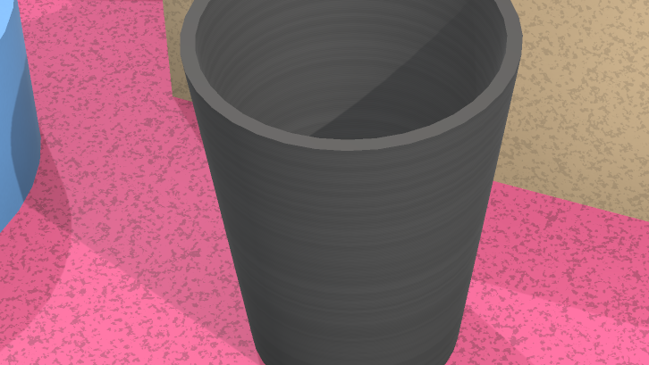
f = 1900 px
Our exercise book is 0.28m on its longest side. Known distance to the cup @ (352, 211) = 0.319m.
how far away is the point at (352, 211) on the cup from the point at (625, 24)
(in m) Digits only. 0.08
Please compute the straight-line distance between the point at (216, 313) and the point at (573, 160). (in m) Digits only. 0.081
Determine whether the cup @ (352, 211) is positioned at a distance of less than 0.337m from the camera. Yep
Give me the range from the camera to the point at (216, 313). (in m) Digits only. 0.382
